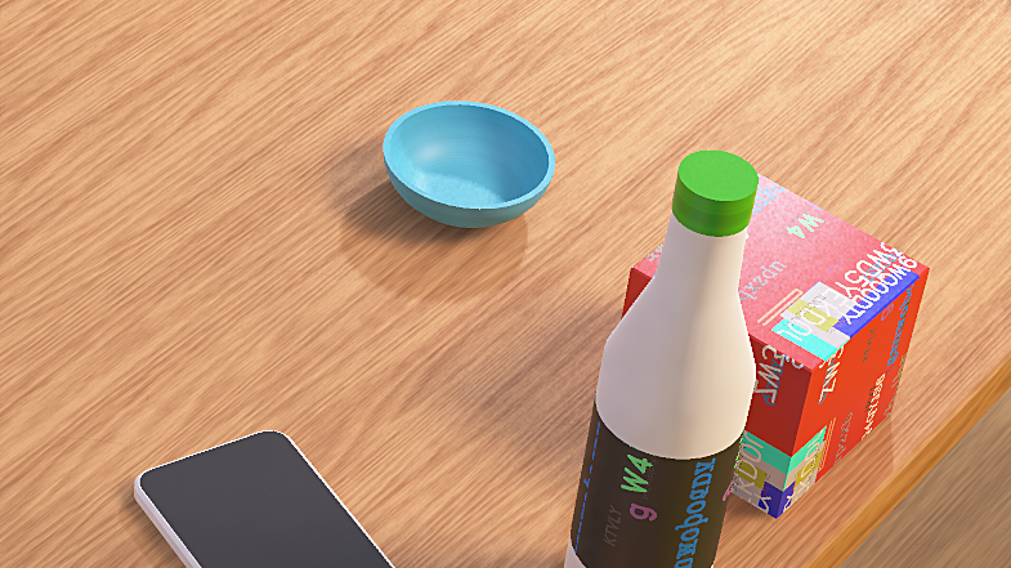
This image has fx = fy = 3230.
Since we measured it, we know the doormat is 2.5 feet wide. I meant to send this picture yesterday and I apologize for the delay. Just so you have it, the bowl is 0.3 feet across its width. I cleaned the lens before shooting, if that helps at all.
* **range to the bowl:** 5.7 feet.
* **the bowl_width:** 0.3 feet.
